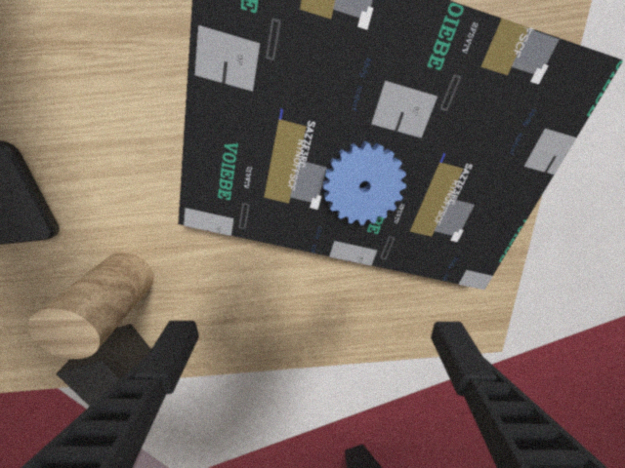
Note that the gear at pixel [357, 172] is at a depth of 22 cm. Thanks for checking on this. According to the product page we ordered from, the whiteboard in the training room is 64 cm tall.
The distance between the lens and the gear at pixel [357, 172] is 22 cm.
